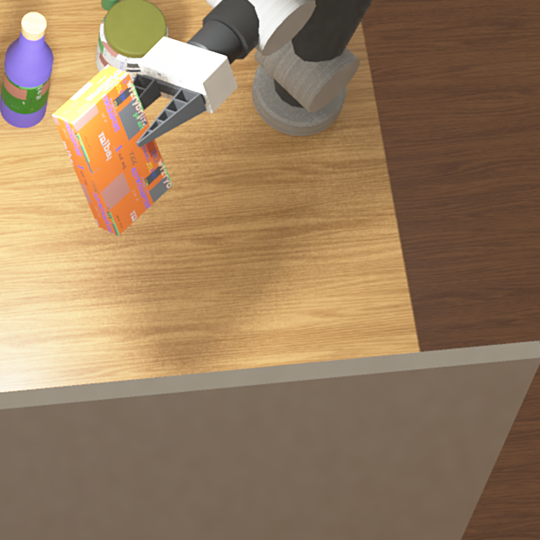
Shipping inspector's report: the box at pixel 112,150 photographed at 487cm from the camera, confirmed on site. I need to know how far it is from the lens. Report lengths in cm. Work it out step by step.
Distance ~ 487.0 cm (from the question)
Answer: 487.0 cm
